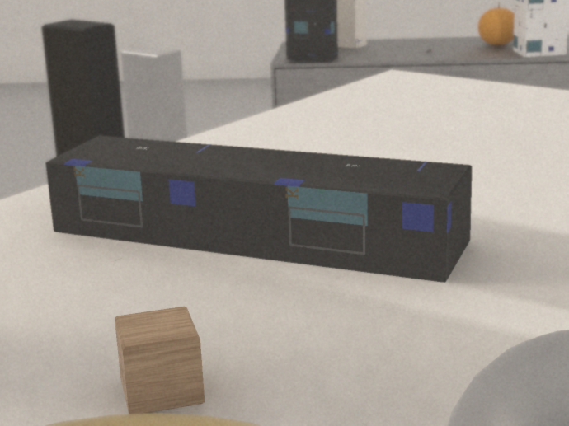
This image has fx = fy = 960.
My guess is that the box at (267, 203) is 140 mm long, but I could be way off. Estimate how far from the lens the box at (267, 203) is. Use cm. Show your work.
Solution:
Actual size ~ 19.8 cm
Edge pixels: (49, 191), (470, 224)
Size in the image = sqrt((470 - 49)**2 + (224 - 191)**2) = 422 px
Depth = focal length * actual size / size in the image = 960 * 19.8 / 422 = 45.0 cm
